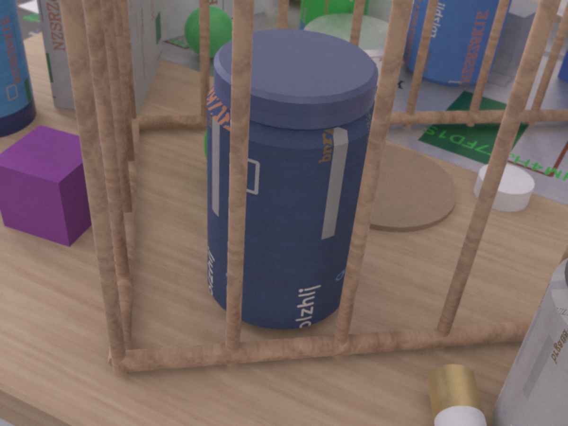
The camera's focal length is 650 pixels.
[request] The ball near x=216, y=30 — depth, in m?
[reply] 0.532 metres
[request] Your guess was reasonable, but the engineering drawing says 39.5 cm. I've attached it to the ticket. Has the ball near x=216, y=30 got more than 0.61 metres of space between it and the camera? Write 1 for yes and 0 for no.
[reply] 0
